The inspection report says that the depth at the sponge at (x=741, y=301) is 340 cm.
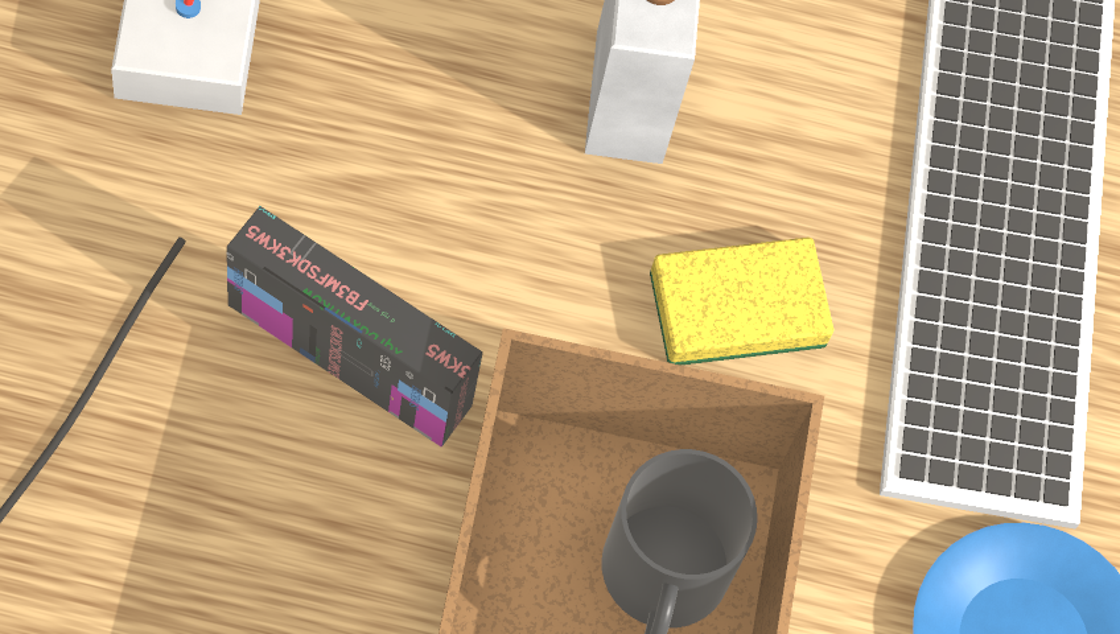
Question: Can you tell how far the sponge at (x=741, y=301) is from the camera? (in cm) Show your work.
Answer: Distance from the camera ≈ 340.0 cm (from the question)
No estimate is needed, so the answer is 340.0 cm.
